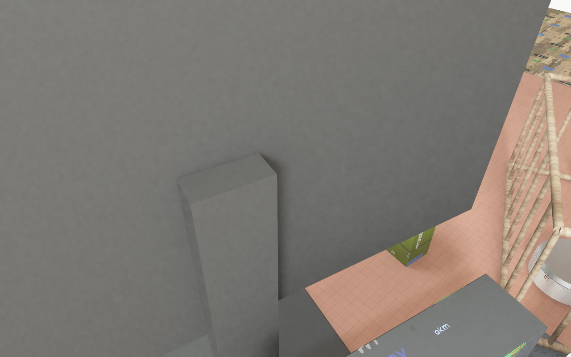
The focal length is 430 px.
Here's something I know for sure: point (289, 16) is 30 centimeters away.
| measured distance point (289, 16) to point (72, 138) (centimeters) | 16.4 |
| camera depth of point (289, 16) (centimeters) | 30 |
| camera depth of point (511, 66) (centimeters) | 46.8 |
